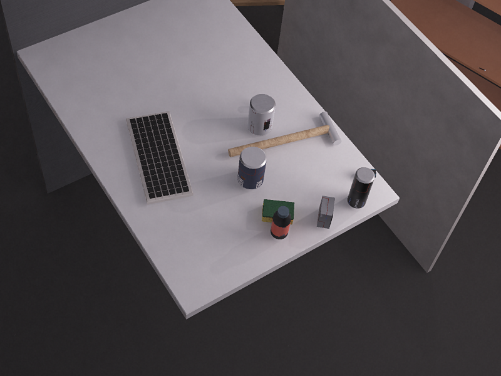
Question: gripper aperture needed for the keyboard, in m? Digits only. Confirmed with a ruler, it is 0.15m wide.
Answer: 0.15

